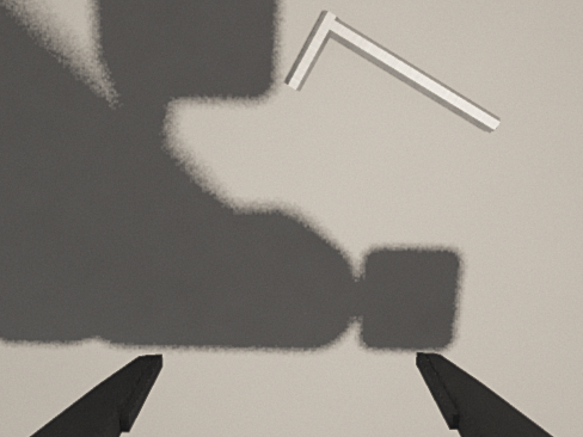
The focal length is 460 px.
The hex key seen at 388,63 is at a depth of 0.12 metres.
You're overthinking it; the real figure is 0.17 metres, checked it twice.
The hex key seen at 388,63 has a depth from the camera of 0.17 metres.
